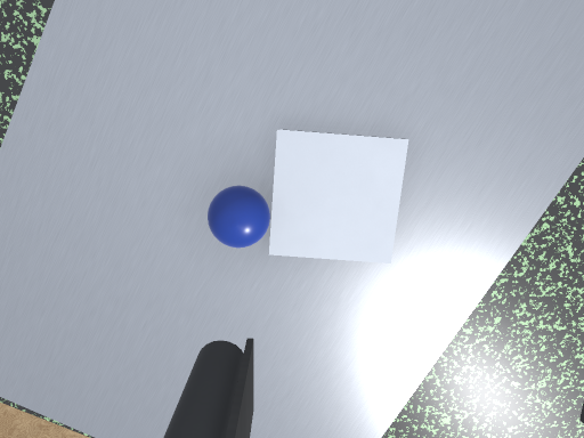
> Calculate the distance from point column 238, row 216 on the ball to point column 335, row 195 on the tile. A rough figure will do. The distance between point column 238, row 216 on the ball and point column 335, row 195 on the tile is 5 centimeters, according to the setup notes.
5 centimeters
